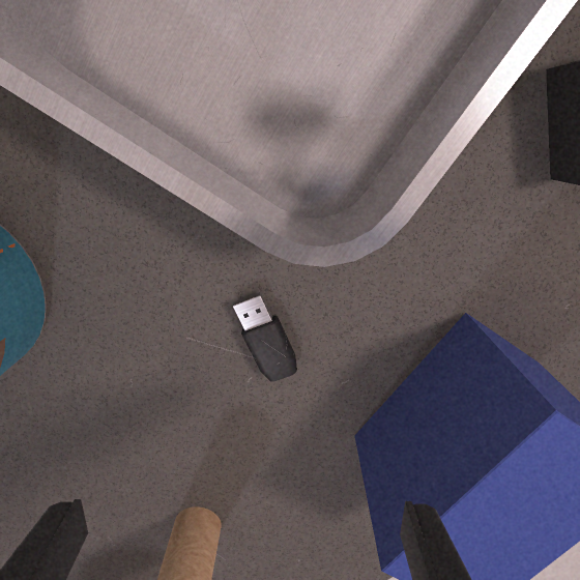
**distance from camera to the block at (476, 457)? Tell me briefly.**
I'd estimate 12.8 cm.

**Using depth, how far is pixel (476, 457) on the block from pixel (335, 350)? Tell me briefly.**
Close to 6.9 cm.

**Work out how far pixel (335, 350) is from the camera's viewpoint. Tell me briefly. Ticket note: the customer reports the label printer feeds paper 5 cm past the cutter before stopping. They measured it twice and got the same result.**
I'd estimate 18.1 cm.

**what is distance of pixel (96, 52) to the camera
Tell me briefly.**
About 13.9 cm from the camera.

